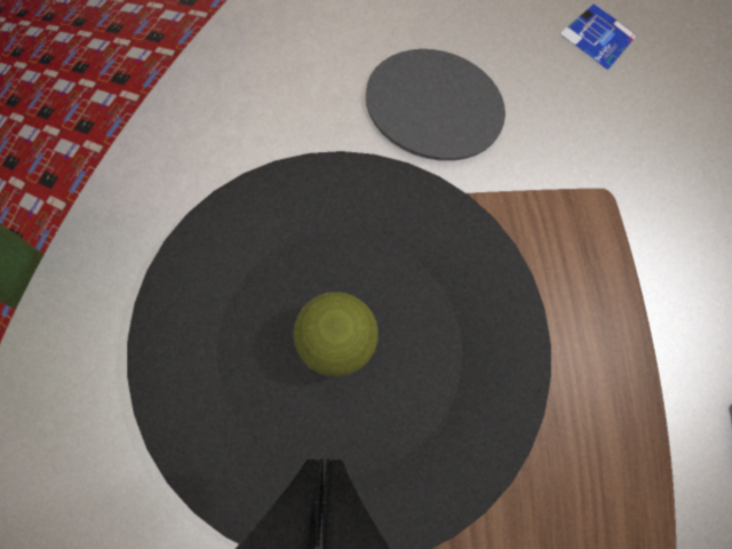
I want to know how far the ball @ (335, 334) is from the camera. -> Approximately 8.3 inches.
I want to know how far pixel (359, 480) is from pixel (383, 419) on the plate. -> Approximately 1.4 inches.
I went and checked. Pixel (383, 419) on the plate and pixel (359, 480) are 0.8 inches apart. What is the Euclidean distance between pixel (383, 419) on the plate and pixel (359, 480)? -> 0.8 inches.
